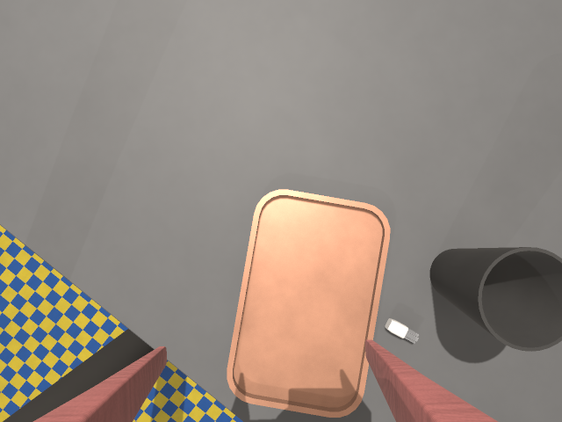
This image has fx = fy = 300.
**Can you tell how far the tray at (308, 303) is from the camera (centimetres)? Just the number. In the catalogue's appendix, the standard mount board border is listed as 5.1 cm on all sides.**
35.8

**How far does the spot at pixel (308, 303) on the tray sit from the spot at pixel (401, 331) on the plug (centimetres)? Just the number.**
11

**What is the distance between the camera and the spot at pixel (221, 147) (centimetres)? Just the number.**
36.4

